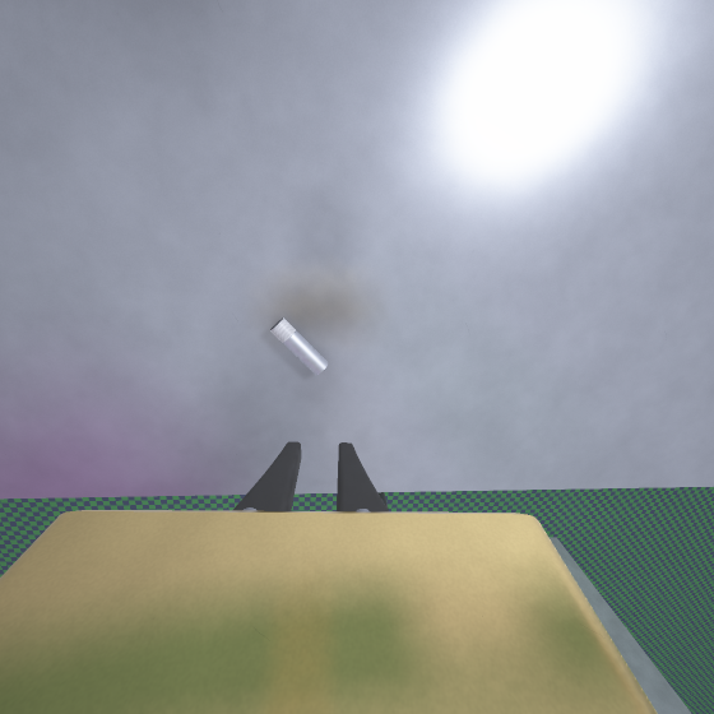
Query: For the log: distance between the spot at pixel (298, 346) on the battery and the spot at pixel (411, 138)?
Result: Roughly 16.1 centimeters
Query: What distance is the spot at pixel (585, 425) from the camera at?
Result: Roughly 31.4 centimeters
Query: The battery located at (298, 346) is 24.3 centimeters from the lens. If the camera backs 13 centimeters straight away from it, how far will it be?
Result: 37.3 centimeters
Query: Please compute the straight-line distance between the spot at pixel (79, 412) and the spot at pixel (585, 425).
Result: Roughly 44.9 centimeters
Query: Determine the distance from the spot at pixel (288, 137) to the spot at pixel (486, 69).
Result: Roughly 13.2 centimeters
